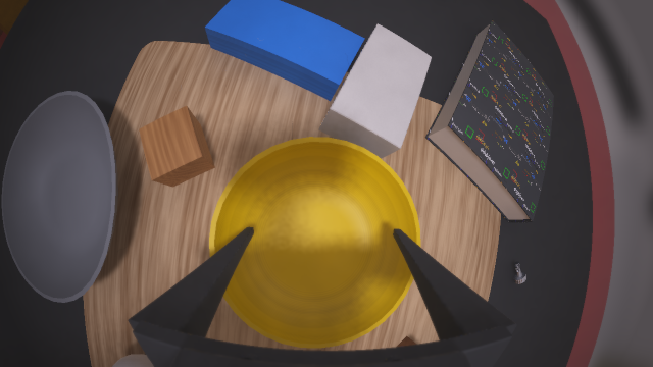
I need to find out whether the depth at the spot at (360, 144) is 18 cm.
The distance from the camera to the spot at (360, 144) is 16.6 cm.
